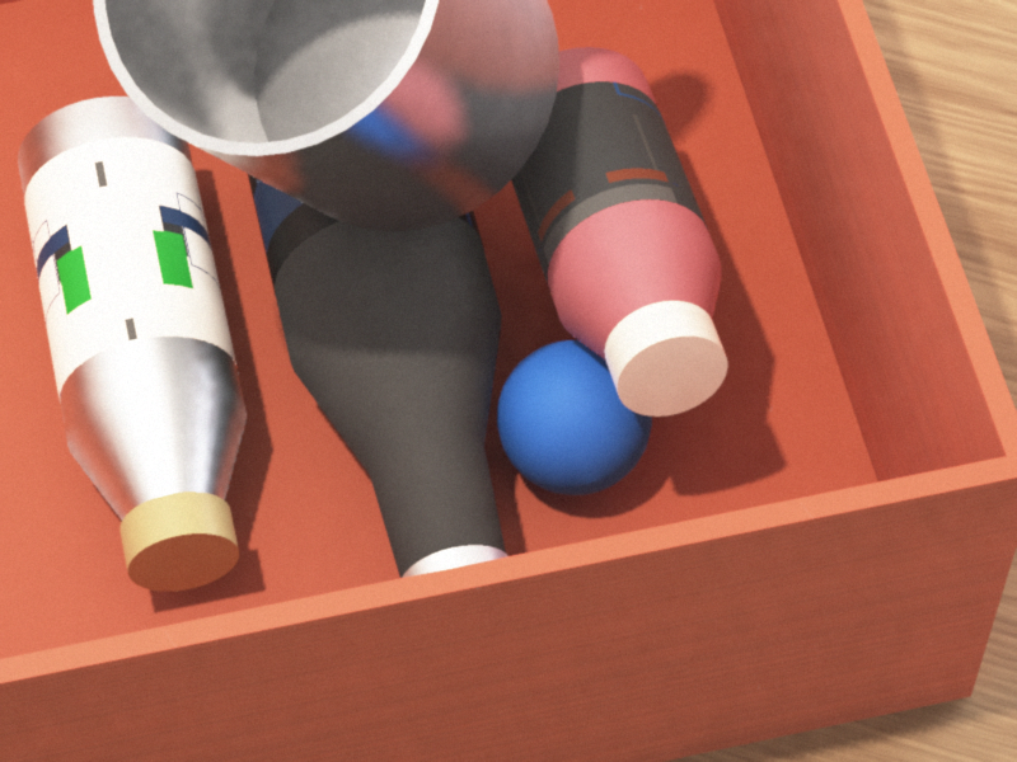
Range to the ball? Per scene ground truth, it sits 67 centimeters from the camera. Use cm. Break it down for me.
Distance ≈ 67.0 cm (your figure)
So the depth is 67.0 cm.
